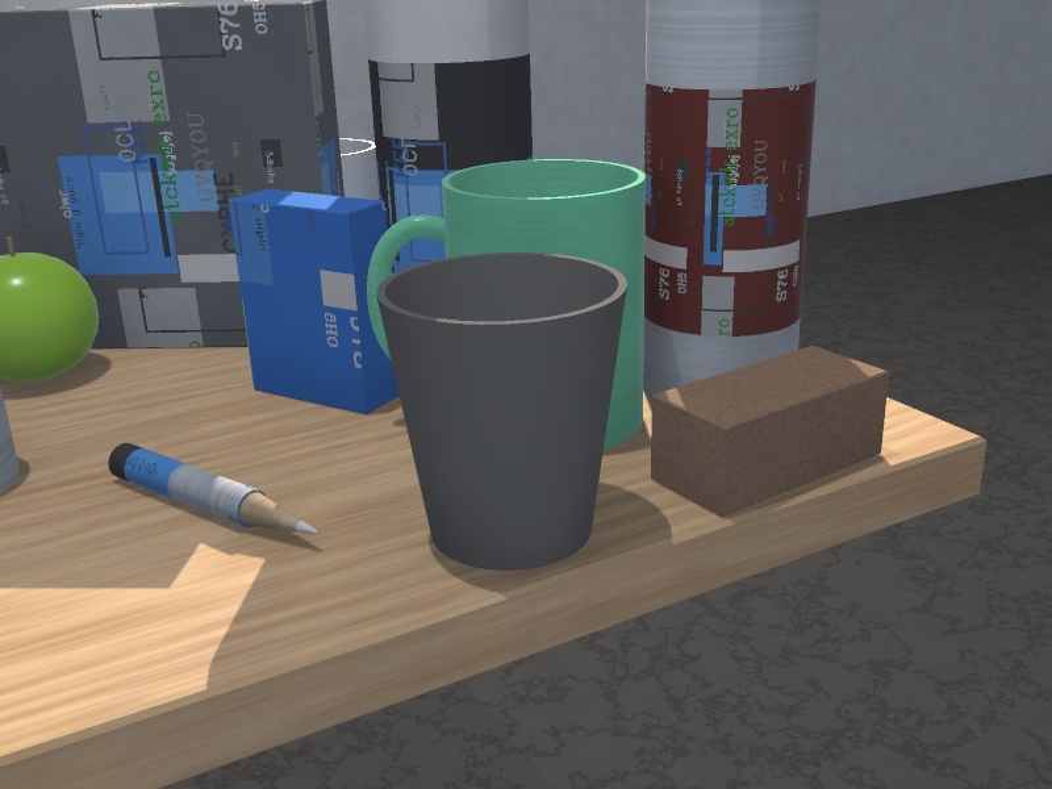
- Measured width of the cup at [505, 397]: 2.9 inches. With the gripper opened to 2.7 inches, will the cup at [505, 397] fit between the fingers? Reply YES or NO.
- NO
